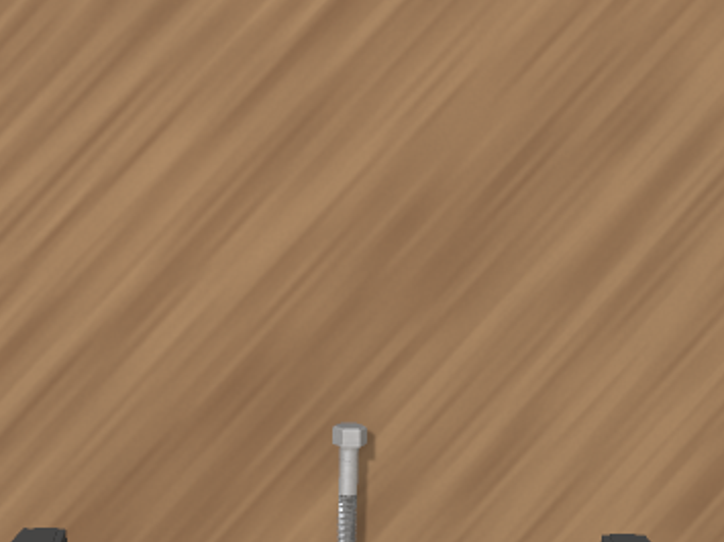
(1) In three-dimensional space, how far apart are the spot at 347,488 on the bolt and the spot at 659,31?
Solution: 8.8 centimeters.
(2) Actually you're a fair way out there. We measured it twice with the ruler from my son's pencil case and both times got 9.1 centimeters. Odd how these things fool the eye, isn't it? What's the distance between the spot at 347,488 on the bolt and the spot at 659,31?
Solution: 9.1 centimeters.
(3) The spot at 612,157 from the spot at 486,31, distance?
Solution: 3 centimeters.
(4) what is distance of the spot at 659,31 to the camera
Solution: 18.8 centimeters.
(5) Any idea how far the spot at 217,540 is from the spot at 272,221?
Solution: 5.3 centimeters.
